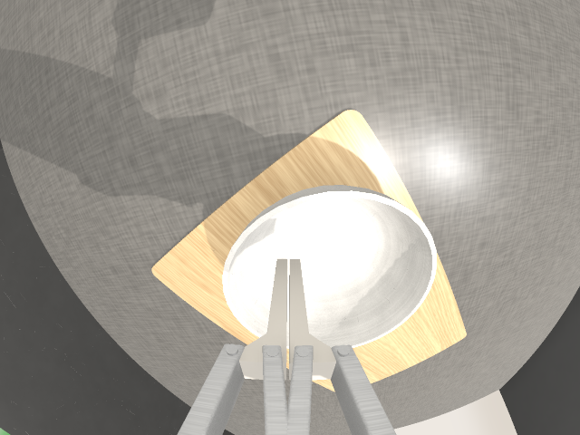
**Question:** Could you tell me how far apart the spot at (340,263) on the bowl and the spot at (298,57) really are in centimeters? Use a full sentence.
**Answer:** In the real scene, the spot at (340,263) on the bowl and the spot at (298,57) are separated by 15.3cm, point to point.

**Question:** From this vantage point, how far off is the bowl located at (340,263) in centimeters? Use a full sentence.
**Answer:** Along the camera's viewing axis, the bowl located at (340,263) is 19.5cm out.

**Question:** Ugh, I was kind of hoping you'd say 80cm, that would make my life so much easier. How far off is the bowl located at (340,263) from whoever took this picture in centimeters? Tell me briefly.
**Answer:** The bowl located at (340,263) sits 19.5cm from the camera.

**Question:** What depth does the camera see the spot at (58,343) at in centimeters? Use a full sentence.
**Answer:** The range from the camera to the spot at (58,343) is 28.5cm.

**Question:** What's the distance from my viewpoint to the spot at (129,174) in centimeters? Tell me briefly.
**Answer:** The depth at the spot at (129,174) is 16.6cm.

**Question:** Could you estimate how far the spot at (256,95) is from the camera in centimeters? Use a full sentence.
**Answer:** The distance between the lens and the spot at (256,95) is 14.2cm.

